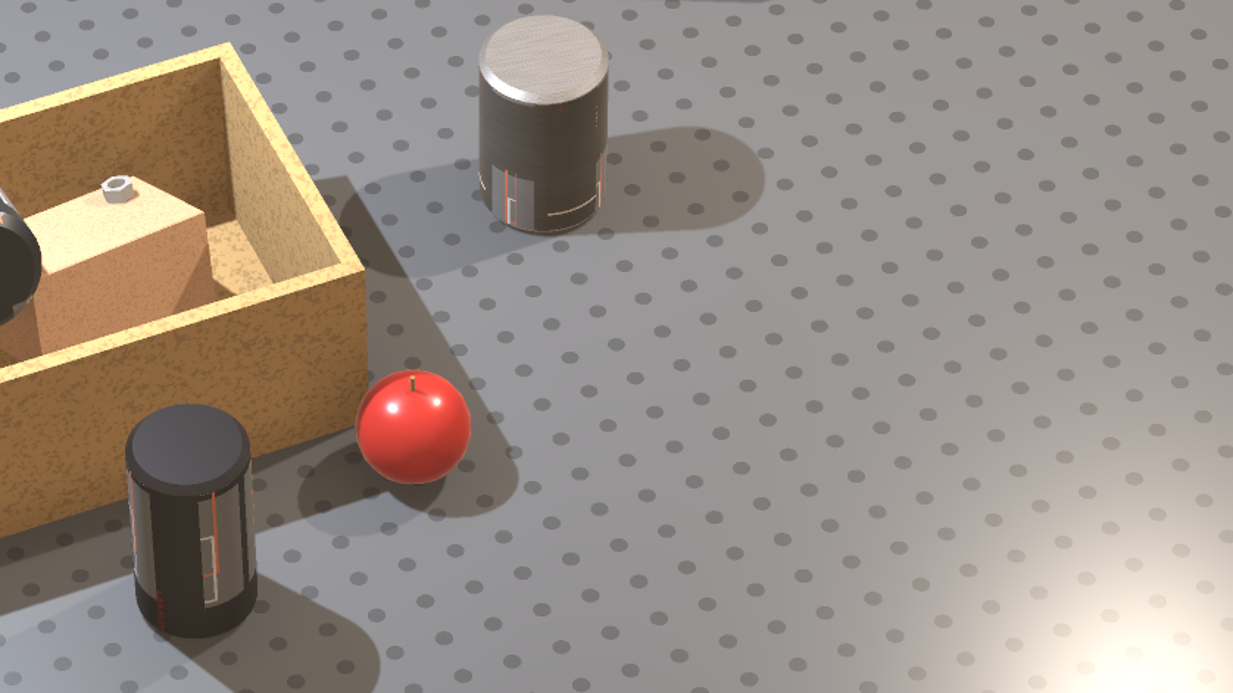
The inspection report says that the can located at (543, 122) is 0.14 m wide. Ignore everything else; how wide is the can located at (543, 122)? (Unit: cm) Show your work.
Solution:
Actual size ≈ 14.0 cm, as given
So the width is 14.0 cm.
